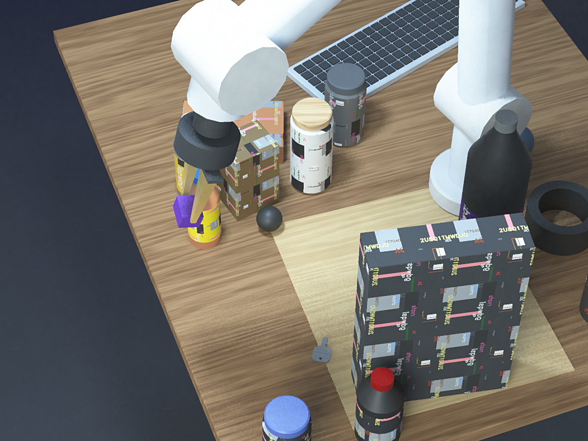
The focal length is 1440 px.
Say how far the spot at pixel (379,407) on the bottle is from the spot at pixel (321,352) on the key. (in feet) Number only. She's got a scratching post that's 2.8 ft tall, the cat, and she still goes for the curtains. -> 0.6
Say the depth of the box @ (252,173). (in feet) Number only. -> 7
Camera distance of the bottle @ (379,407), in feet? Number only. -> 6.1
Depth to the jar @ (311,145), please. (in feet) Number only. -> 7.1
